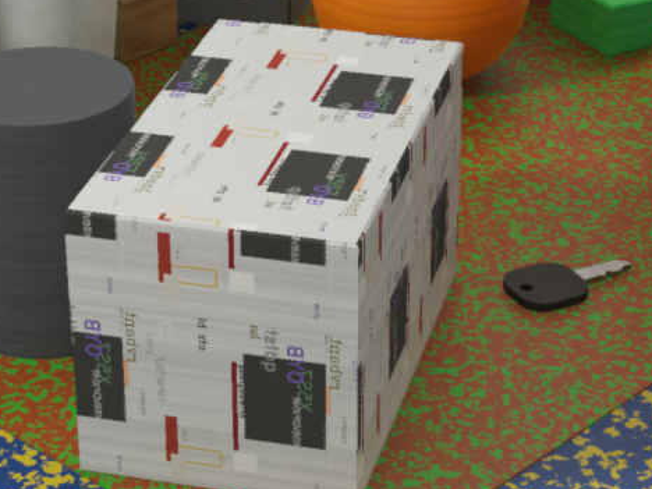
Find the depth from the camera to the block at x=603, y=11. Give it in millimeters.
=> 781 mm
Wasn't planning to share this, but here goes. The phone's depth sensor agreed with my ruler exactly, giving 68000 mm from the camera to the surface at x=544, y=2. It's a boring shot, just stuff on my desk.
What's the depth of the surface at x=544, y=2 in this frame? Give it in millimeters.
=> Roughly 832 mm. The 68000 mm figure must have the wrong number or unit.
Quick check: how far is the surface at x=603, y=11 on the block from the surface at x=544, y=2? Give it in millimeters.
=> 55 mm
